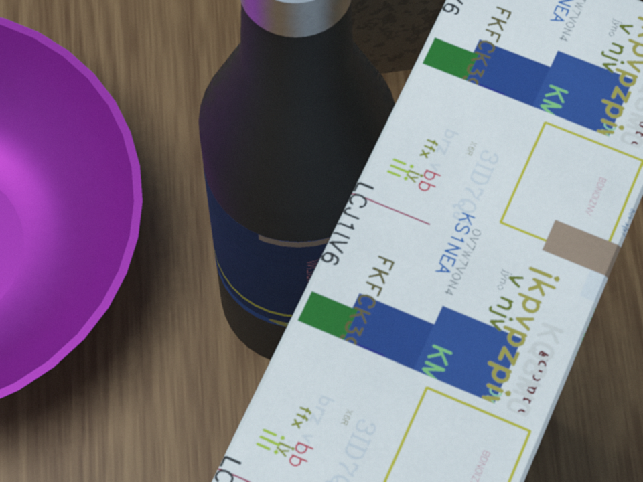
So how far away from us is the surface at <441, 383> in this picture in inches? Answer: 13.6
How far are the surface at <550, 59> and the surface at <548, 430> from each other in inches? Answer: 11.1
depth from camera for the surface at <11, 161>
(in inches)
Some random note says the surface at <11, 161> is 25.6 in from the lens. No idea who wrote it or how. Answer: 26.3
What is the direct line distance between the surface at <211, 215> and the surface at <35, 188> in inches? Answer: 4.8
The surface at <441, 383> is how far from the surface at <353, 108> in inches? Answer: 6.5
